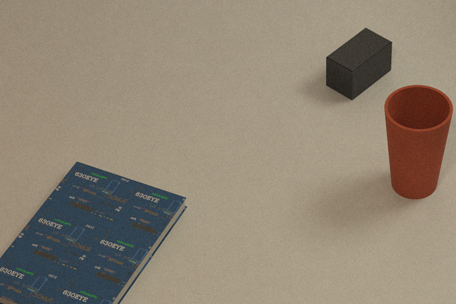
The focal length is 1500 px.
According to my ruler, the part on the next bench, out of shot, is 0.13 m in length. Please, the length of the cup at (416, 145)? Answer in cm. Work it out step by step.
Distance ≈ 146.4 cm
Edges: (400, 195), (423, 85)
Span in pixels = √((423 - 400)² + (195 - 85)²) = 112 px
Real span = distance × span in pixels / focal length = 146.4 × 112 / 1500 = 10.9 cm
